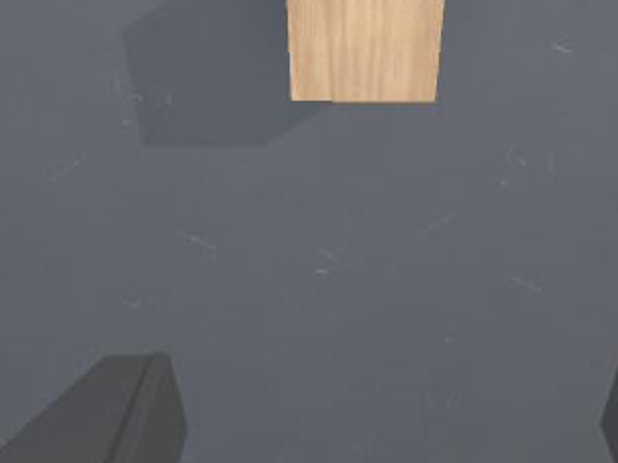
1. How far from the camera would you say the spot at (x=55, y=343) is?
I'd estimate 38.8 centimetres.
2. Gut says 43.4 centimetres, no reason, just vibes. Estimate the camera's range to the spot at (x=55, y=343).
I'd say 38.8 centimetres.
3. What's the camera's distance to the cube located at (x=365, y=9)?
21.3 centimetres from the camera.
